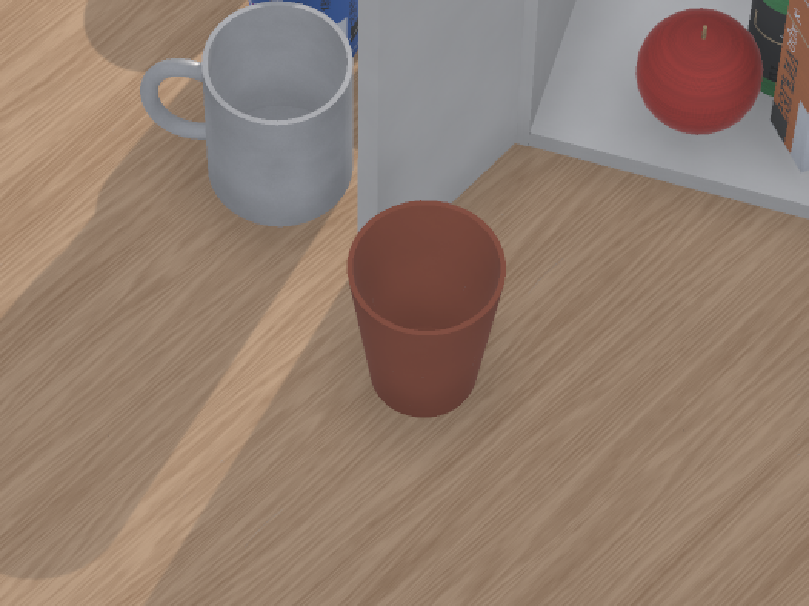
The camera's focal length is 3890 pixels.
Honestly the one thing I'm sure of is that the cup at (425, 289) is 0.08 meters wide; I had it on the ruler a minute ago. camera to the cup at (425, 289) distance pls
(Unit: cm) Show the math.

Real size = 8.0 cm (your figure)
Opposite edges: (350, 287), (490, 327)
Apparent size = √((490 − 350)² + (327 − 287)²) = 146 px
Depth = focal length × real size ÷ apparent size = 3890 × 8.0 ÷ 146 = 213.2 cm
